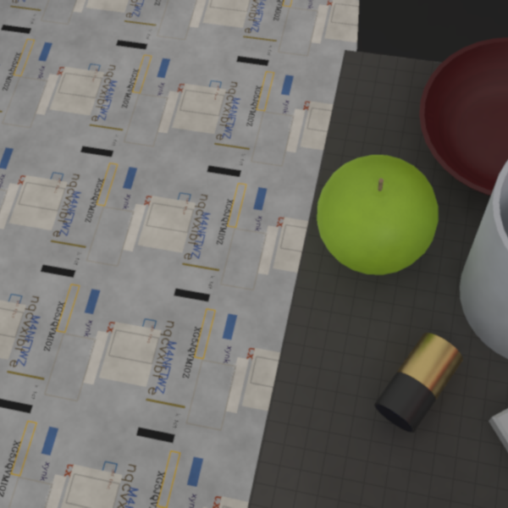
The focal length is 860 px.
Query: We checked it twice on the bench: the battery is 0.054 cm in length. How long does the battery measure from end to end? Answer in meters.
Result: It looks closer to 0.054 meters, so I'd double-check that 0.054 cm.
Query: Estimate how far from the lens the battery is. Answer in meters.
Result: 0.465 meters.
